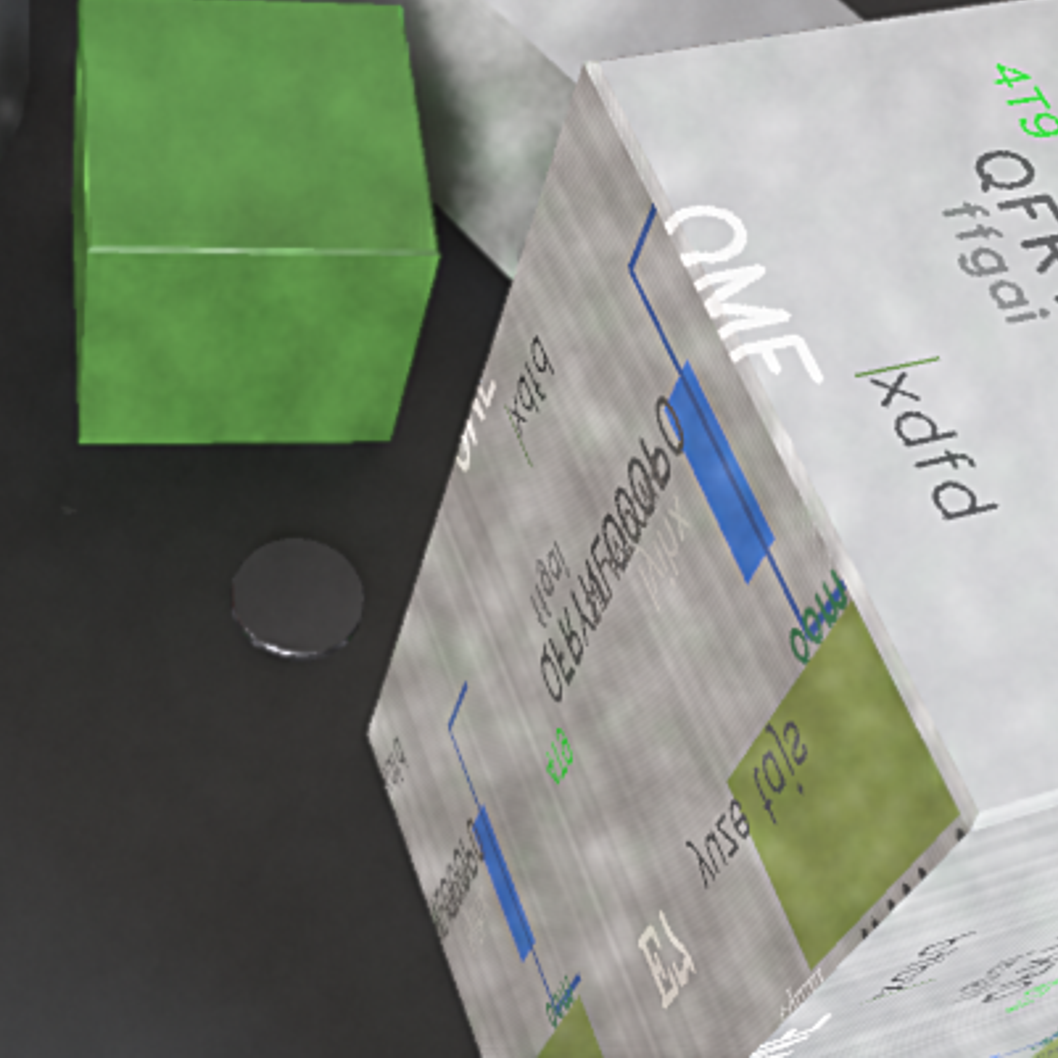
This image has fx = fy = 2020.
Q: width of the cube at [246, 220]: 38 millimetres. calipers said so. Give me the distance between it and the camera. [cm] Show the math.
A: Physical size: about 3.8 cm (your figure)
Opposite edges: (75, 218), (431, 218)
Apparent size = 431 - 75 = 356 px
Distance from the camera = focal length * physical size / apparent size = 2020 * 3.8 / 356 = 21.6 cm
